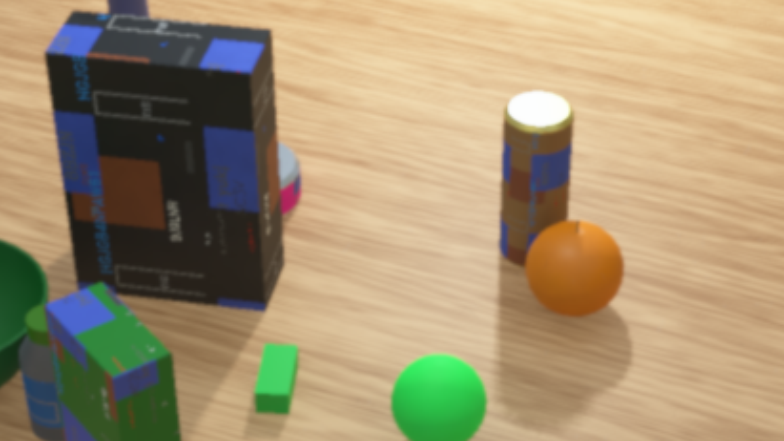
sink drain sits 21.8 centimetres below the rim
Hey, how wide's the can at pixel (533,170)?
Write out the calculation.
Distance from the camera ≈ 143.3 cm
Opposite edges: (502, 179), (568, 183)
Apparent size = √((568 - 502)² + (183 - 179)²) = 66 px
Focal length ≈ 1880 px
Actual size = distance from the camera · apparent size / focal length = 143.3 · 66 / 1880 = 5.0 cm
